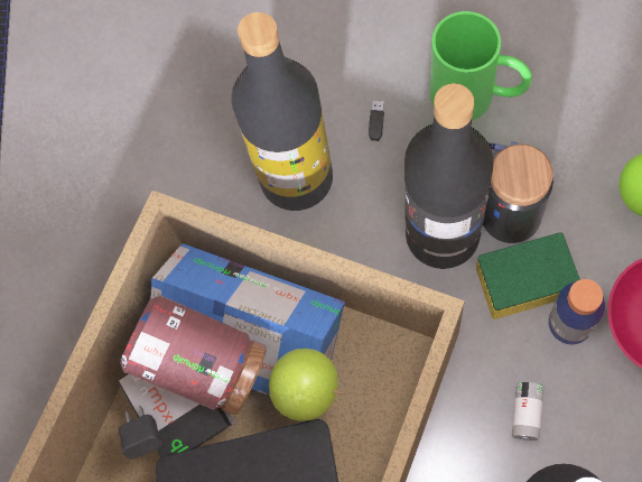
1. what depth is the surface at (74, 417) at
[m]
Approx. 0.96 m.
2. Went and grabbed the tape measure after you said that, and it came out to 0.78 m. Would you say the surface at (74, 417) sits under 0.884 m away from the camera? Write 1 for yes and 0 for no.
1
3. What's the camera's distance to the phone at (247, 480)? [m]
Approx. 0.759 m.
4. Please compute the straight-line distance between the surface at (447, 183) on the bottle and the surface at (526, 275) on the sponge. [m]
Approx. 0.153 m.
